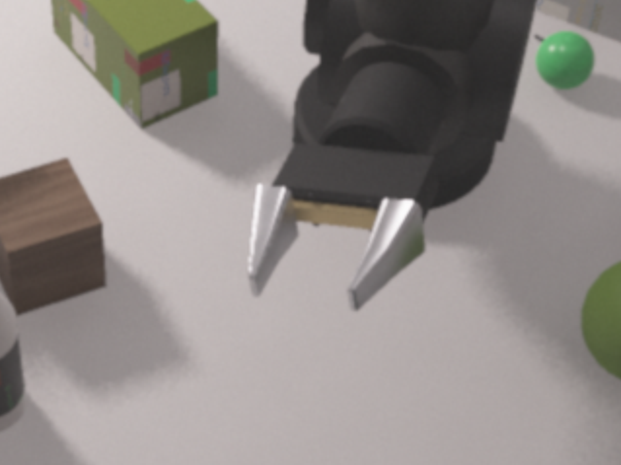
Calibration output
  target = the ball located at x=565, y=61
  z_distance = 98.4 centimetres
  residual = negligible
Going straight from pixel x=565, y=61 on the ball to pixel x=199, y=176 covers 23.5 centimetres.
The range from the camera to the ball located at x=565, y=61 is 98.4 centimetres.
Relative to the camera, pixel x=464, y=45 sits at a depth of 81 centimetres.
